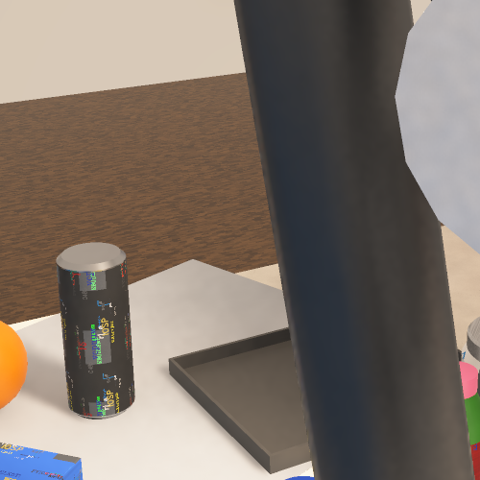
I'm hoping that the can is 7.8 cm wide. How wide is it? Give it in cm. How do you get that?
Distance ≈ 89.0 cm
Opposite edges: (63, 333), (130, 328)
Span in pixels = sqrt((130 - 63)^2 + (333 - 328)^2) = 67 px
Focal length ≈ 1140 px
True span = distance * span in pixels / focal length = 89.0 * 67 / 1140 = 5.2 cm
